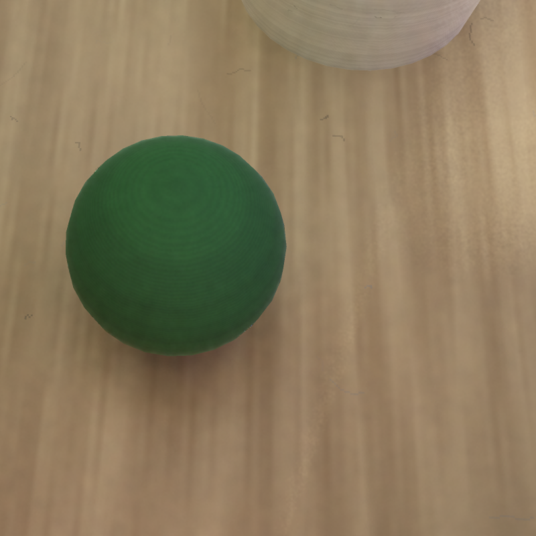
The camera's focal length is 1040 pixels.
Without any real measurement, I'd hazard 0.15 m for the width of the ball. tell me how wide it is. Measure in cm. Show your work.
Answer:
Distance from the camera ~ 21.7 cm
Endpoints: (98, 168), (253, 323)
Span in pixels = sqrt((253 - 98)**2 + (323 - 168)**2) = 219 px
True span = distance from the camera * span in pixels / focal length = 21.7 * 219 / 1040 = 4.6 cm
